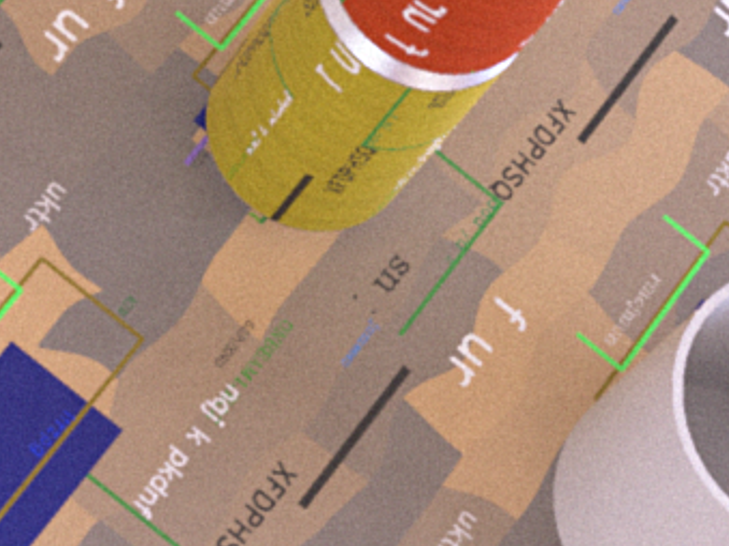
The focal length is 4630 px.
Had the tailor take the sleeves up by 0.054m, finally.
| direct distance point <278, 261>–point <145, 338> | 0.05m. |
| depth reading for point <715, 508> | 1.32m. |
